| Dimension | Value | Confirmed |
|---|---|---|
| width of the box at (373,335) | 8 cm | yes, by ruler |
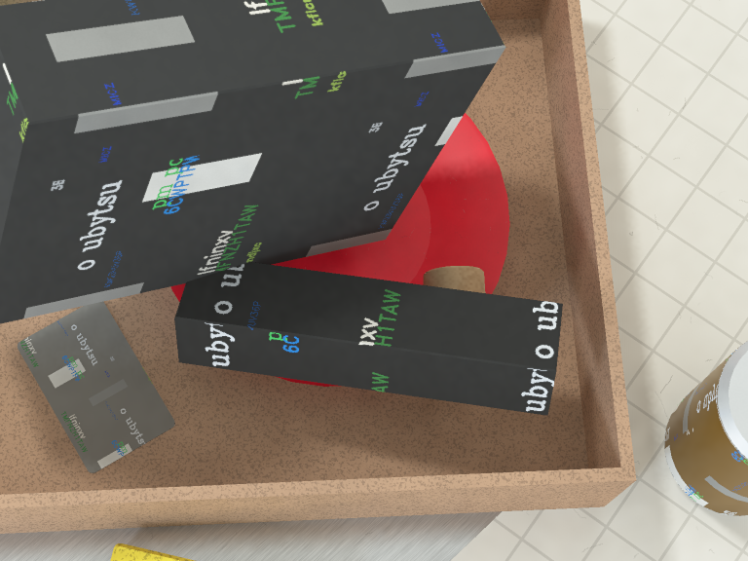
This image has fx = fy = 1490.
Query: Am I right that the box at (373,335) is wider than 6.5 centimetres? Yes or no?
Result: yes
